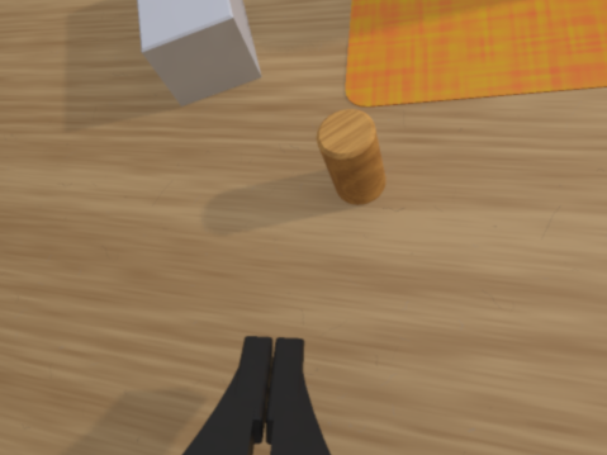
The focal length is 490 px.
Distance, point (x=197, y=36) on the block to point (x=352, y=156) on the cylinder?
4 inches
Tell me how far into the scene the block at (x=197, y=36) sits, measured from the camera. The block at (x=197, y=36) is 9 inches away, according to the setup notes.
9 inches
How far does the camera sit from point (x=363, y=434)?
6.9 inches
